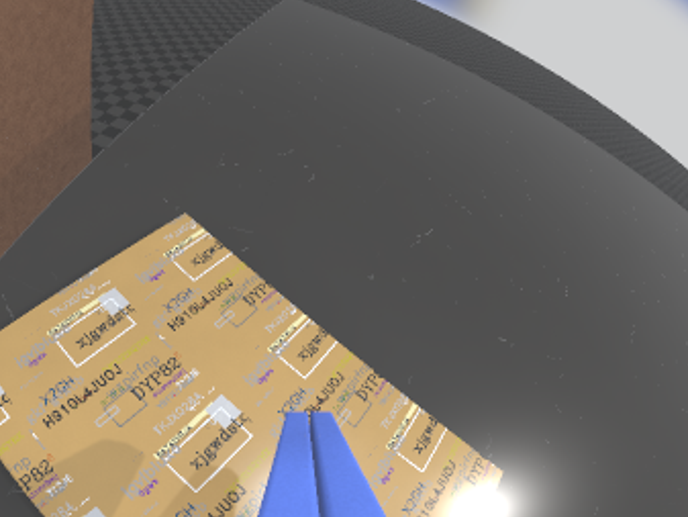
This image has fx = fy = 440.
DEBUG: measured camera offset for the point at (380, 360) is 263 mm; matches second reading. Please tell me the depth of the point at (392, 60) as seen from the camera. 590 mm.
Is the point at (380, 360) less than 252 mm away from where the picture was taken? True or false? False.
